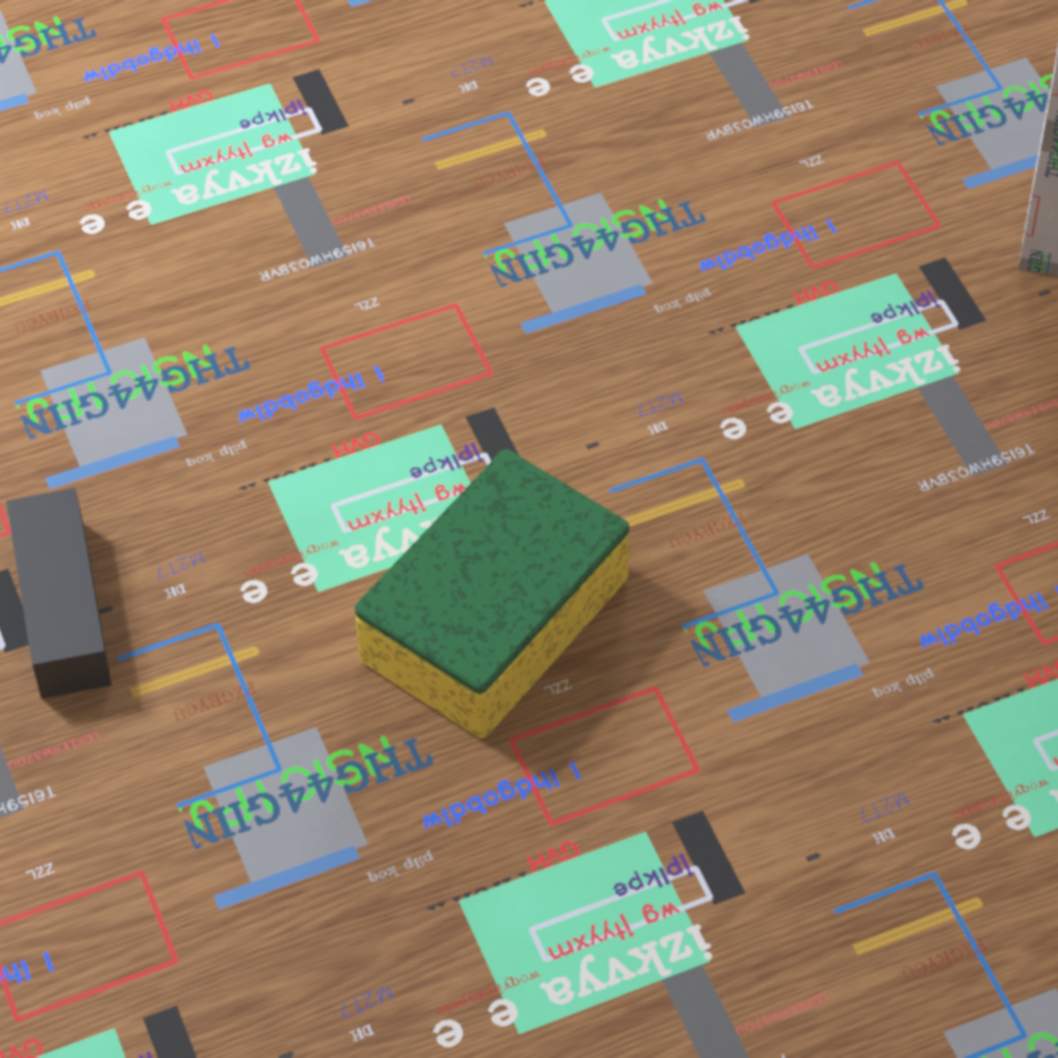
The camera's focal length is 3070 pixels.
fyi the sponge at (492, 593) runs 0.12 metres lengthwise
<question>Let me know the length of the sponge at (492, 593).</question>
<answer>0.12 metres</answer>
